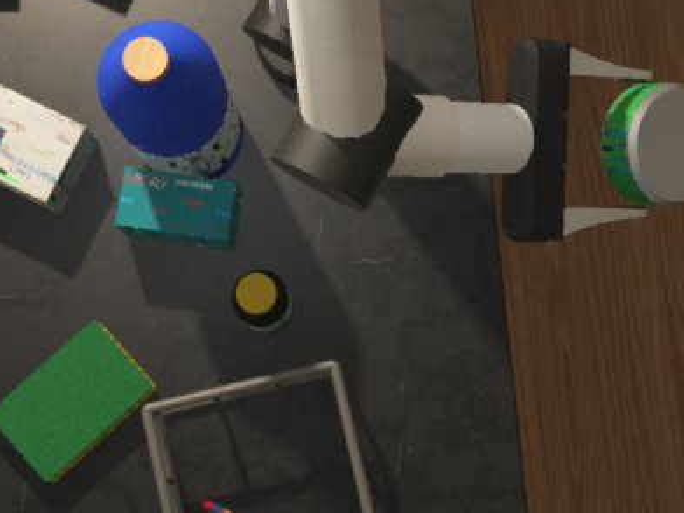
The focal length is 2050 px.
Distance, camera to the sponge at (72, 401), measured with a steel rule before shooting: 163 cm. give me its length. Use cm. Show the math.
Distance = 163.0 cm (given)
Endpoints: (17, 451), (127, 353)
Apparent span = √((127 − 17)² + (451 − 353)²) = 147 px
Physical span = distance × apparent span / focal length = 163.0 × 147 / 2050 = 11.7 cm
